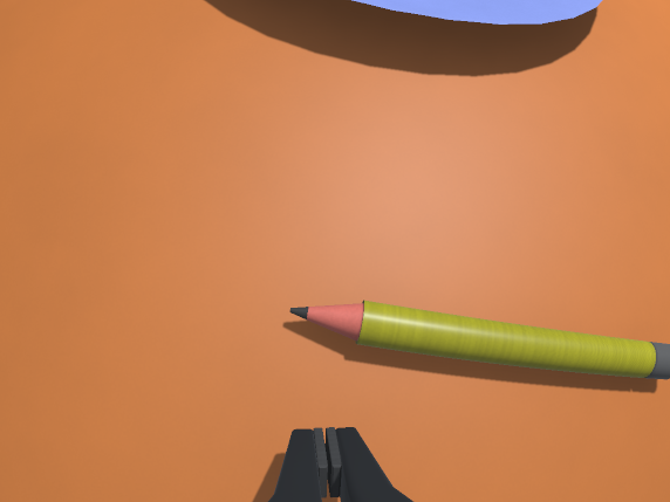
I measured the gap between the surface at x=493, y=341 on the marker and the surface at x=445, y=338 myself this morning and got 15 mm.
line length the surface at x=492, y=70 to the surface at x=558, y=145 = 42 mm
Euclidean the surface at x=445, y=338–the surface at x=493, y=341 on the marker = 15 mm
